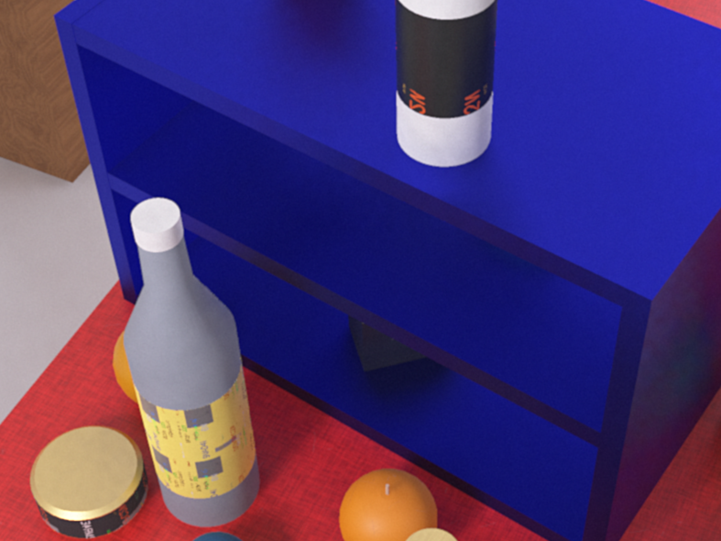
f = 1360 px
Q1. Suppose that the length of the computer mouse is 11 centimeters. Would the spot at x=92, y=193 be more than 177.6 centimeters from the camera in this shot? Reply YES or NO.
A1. YES.

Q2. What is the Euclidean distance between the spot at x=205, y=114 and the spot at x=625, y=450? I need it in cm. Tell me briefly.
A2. About 44.6 centimeters.

